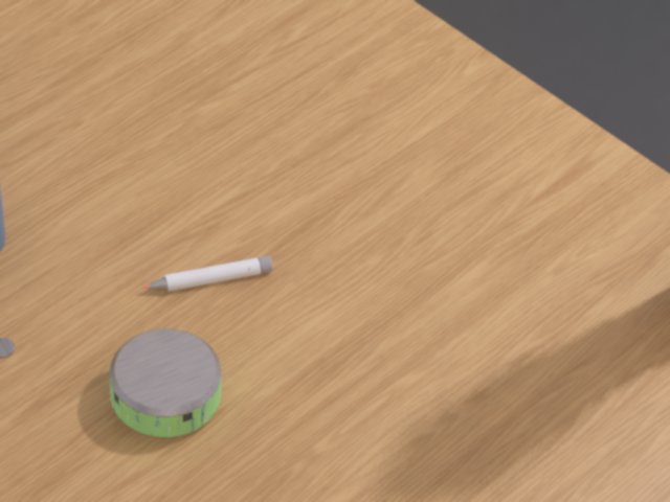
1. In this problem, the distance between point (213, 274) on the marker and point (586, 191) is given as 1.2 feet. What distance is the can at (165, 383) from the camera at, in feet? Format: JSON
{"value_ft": 5}
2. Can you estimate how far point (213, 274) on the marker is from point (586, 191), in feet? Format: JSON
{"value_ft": 1.2}
